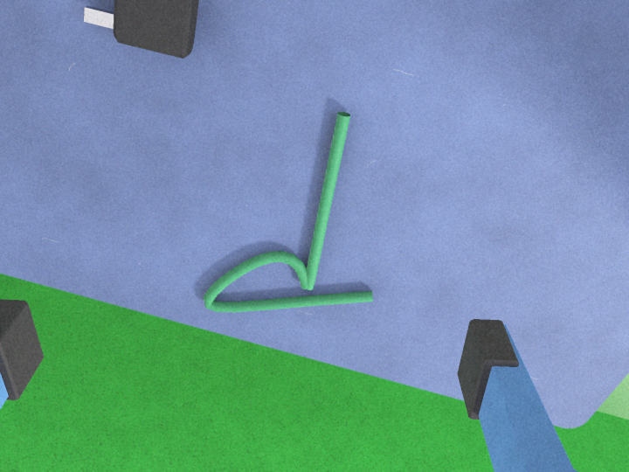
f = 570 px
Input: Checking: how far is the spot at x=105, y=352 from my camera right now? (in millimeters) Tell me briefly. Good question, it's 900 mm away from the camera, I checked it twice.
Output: Based on your figure, 900 mm.
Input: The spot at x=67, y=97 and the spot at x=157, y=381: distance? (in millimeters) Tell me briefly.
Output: 629 mm
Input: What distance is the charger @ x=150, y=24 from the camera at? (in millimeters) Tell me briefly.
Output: 304 mm from the camera.
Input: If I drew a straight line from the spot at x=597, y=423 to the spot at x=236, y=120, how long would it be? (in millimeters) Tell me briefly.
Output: It comes to 1113 mm.
